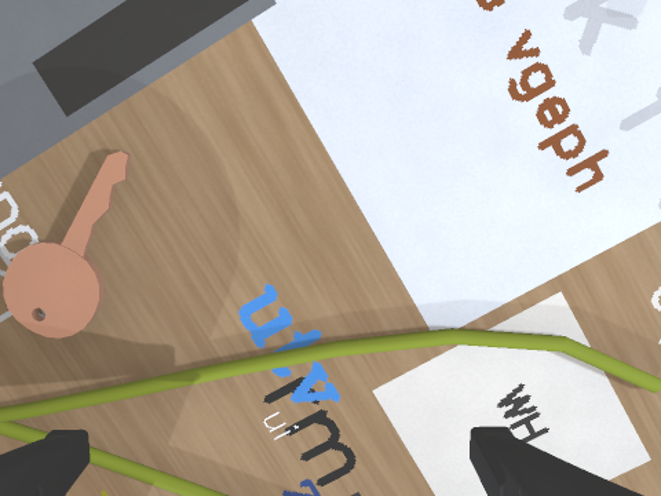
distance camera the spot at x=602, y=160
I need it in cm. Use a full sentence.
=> In camera coordinates, the spot at x=602, y=160 has a depth of 17.3 cm.
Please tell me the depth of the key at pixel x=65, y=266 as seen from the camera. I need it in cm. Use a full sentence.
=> Seen from the camera, the key at pixel x=65, y=266 lies at a depth of 17.7 cm.
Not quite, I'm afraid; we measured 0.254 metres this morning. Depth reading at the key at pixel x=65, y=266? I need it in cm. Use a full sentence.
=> Relative to the camera, the key at pixel x=65, y=266 sits at a depth of 25.4 cm.
